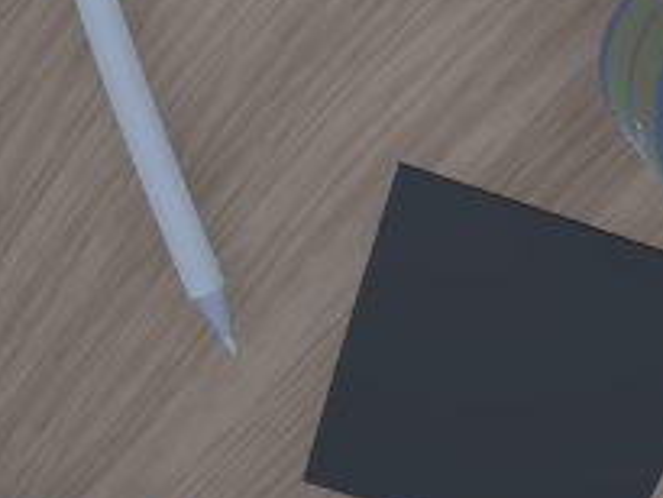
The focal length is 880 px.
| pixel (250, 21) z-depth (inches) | 8 |
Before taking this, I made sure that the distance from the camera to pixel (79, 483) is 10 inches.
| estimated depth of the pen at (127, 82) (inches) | 8 |
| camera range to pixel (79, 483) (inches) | 10 |
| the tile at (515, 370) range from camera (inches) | 8 |
